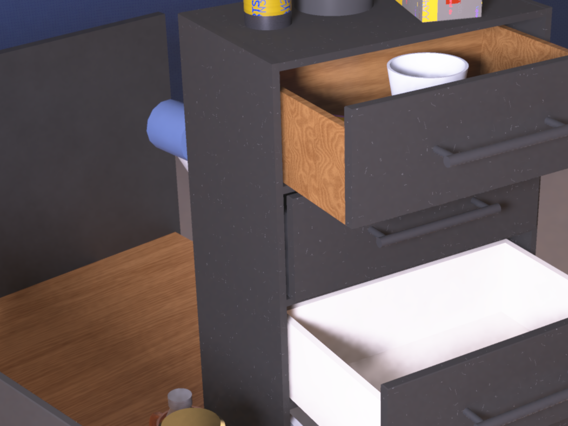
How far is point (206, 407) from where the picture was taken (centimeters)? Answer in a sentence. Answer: The scene depth at point (206, 407) is 153.3 centimetres.
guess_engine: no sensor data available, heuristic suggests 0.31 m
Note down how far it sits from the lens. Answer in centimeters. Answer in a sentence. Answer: The z-distance from the camera to point (206, 407) is 153.3 centimetres.
